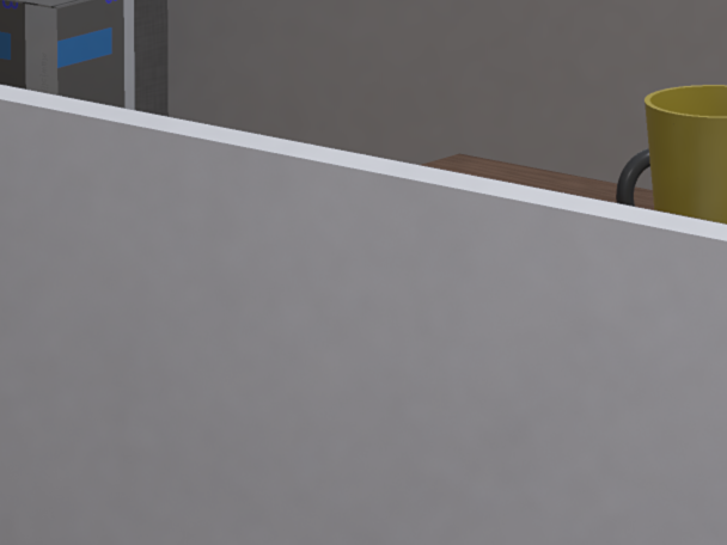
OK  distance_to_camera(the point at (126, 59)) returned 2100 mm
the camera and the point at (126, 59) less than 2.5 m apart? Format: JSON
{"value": true}
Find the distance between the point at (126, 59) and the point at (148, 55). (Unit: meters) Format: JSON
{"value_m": 3.18}
